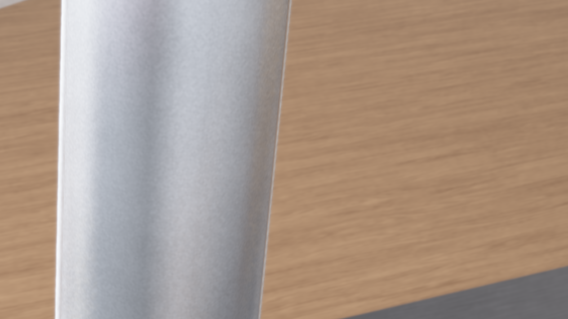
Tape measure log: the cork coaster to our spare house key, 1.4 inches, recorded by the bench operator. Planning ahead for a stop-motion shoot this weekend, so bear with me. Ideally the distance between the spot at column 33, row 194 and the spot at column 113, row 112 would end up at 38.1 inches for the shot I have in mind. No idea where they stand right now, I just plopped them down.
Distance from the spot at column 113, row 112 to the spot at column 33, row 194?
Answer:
~87 inches.
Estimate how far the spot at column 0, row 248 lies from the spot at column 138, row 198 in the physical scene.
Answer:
~79.1 inches.
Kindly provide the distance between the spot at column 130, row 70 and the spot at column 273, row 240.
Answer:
~75.4 inches.
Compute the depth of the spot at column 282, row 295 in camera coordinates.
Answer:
~74.6 inches.
